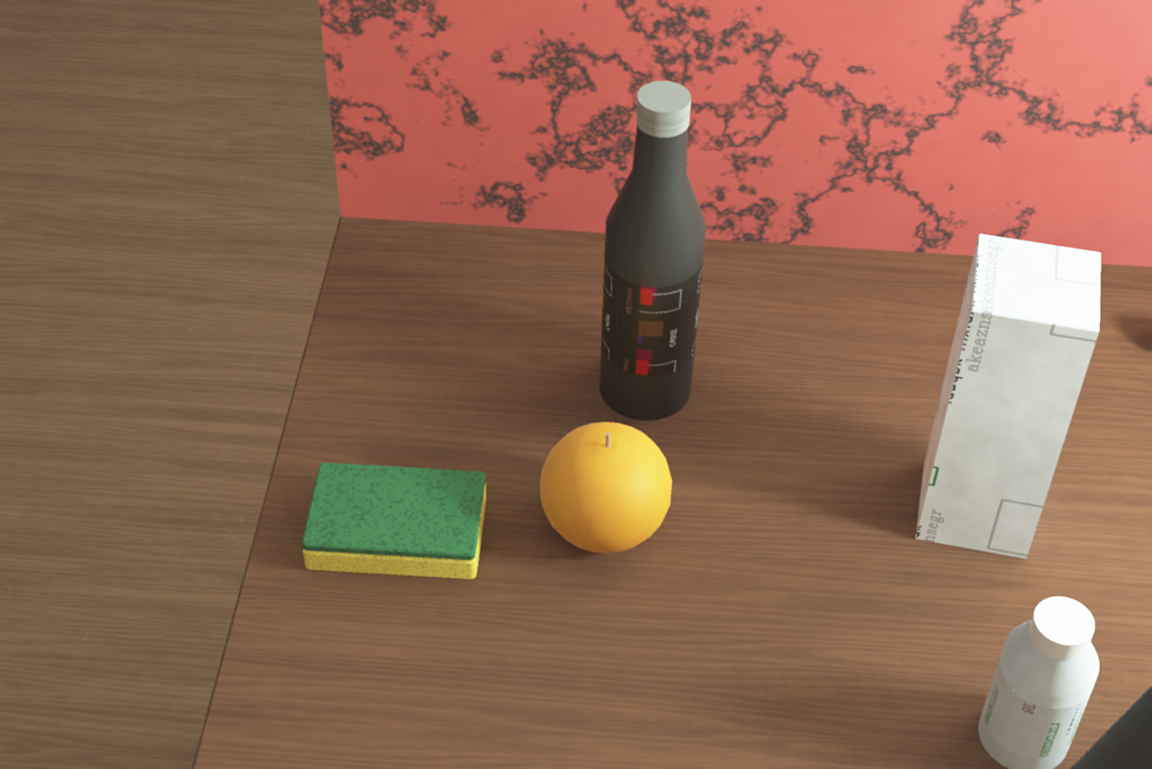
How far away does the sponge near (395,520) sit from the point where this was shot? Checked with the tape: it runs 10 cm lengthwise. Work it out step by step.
True size ≈ 10.0 cm (given)
Edge pixels: (307, 515), (482, 525)
Size in pixels = √((482 - 307)² + (525 - 515)²) = 175 px
Focal length ≈ 1720 px
Distance from the camera = focal length × true size / size in pixels = 1720 × 10.0 / 175 = 98.3 cm
